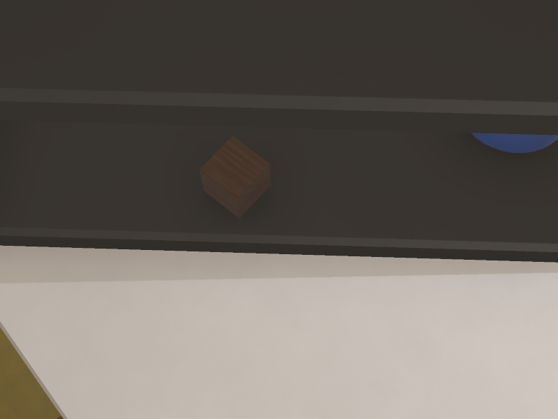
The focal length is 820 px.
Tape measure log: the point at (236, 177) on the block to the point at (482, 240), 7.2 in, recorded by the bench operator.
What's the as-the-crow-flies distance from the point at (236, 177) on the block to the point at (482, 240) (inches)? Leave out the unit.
7.2
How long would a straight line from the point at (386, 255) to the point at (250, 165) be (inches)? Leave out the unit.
4.8
